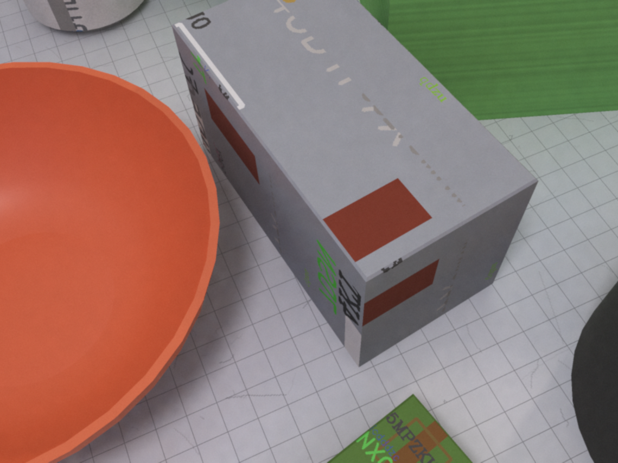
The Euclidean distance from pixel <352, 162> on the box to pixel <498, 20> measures 0.098 meters.
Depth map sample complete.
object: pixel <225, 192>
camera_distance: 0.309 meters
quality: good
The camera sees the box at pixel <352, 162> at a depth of 0.222 meters.
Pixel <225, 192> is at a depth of 0.309 meters.
